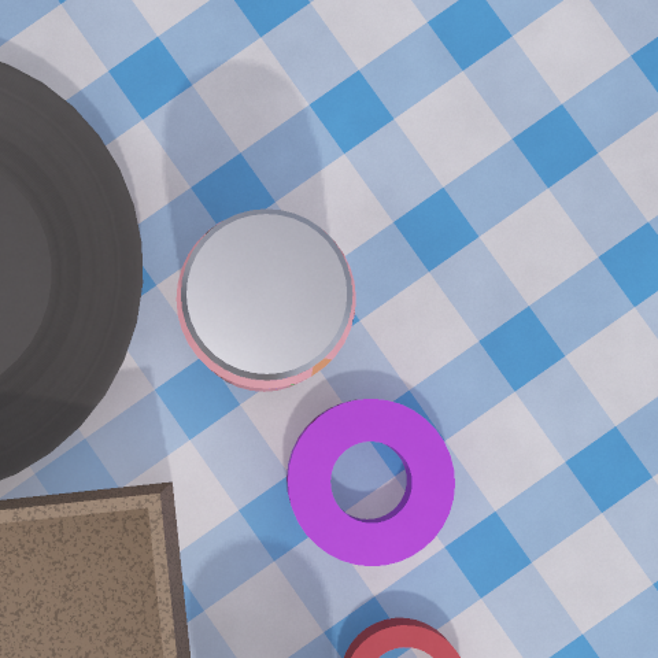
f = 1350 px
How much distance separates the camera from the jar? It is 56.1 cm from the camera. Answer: 56.1 cm
